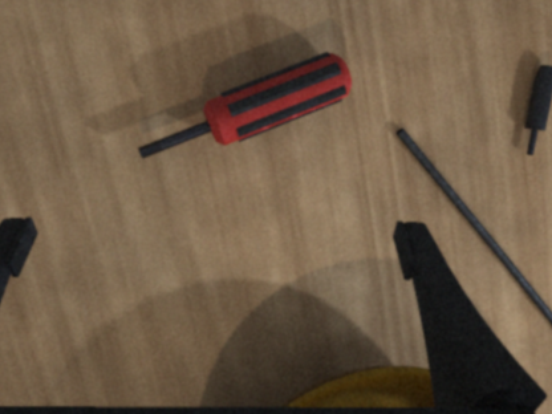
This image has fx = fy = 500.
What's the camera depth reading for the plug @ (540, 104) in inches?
10.5 inches.
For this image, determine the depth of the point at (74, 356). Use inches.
10 inches.
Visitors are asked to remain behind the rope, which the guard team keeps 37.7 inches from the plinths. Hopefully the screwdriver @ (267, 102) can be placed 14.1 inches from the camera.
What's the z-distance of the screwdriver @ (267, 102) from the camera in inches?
8.7 inches.
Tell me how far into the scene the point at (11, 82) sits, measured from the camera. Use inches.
8.6 inches.
